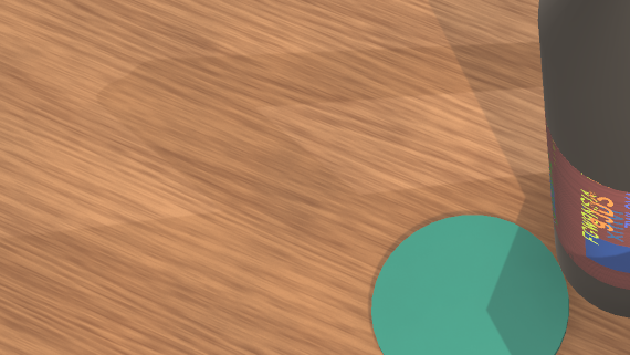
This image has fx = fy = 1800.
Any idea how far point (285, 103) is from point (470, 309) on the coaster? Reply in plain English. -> Estimated: 15.9 centimetres.
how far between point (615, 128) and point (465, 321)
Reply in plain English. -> Looks like 22.3 centimetres.
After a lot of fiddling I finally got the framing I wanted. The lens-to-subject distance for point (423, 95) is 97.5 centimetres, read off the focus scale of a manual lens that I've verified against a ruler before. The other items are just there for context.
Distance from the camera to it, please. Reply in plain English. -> Based on your figure, 97.5 centimetres.
